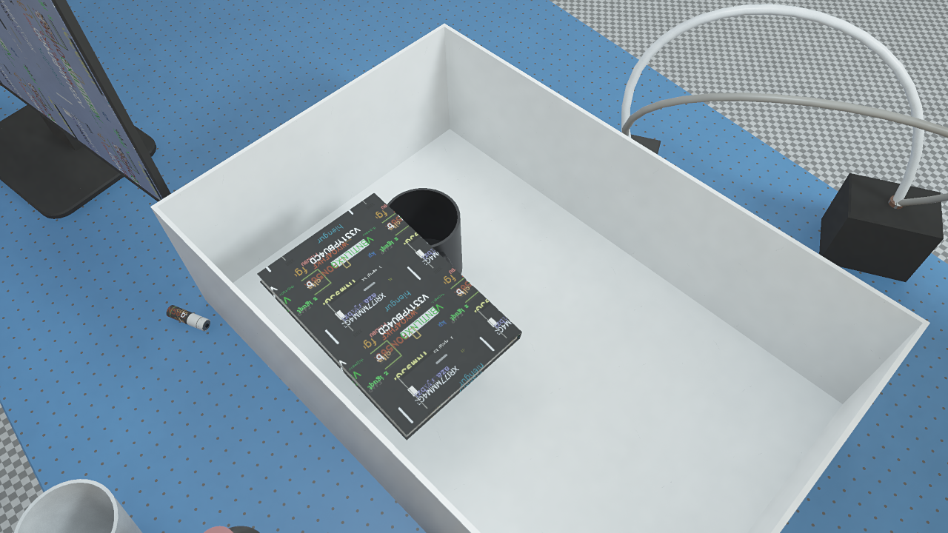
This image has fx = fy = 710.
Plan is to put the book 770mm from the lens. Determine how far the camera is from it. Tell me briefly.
Around 691mm.
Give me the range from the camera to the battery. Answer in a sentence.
The depth is 806mm.
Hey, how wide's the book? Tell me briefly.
Approximately 151mm.
